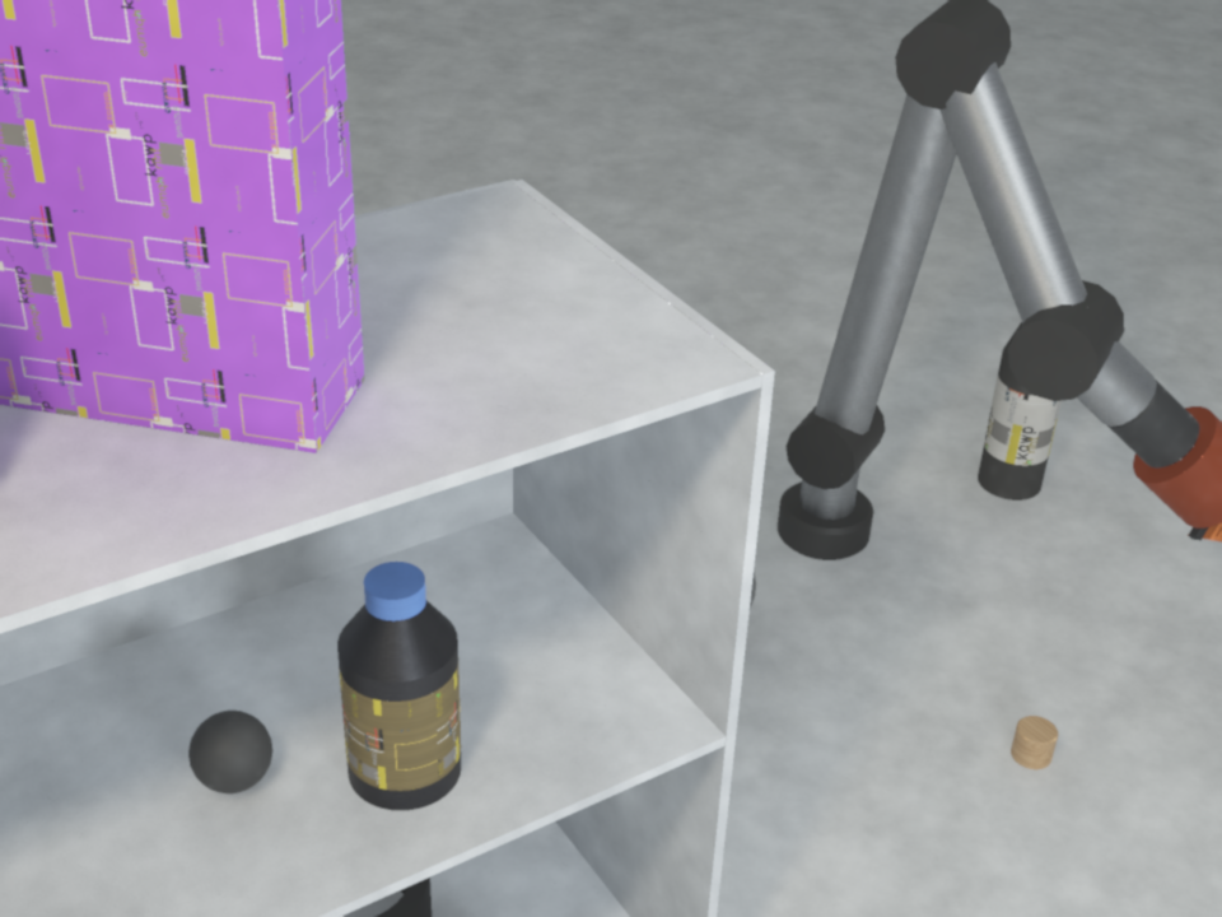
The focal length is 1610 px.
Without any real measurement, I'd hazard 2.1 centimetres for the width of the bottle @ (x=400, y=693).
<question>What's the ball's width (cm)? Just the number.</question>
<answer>4.1</answer>
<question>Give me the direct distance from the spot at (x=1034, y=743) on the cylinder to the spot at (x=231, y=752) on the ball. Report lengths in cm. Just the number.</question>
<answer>63.7</answer>
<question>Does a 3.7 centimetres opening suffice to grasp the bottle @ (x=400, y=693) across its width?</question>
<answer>nope</answer>
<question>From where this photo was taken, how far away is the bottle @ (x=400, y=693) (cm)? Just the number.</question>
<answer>78.8</answer>
